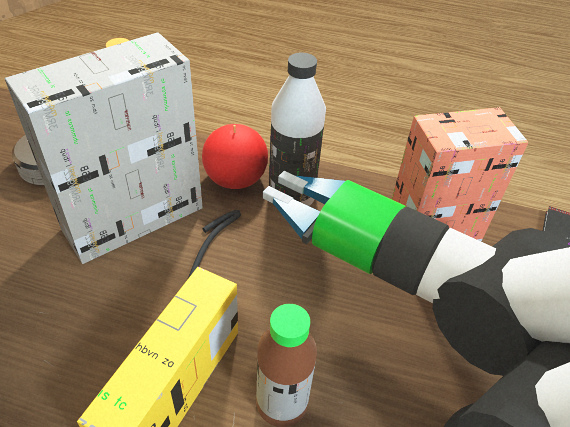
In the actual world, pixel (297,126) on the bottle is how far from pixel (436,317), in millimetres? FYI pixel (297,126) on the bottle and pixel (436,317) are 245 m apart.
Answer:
It looks closer to 245 millimeters, so I'd double-check that 245 m.
